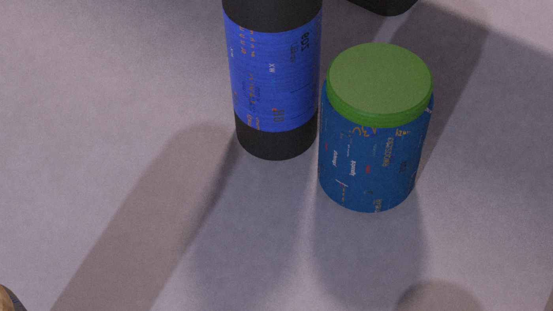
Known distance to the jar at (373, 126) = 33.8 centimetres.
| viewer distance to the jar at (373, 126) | 33.8 centimetres |
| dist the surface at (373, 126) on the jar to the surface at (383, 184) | 5 centimetres |
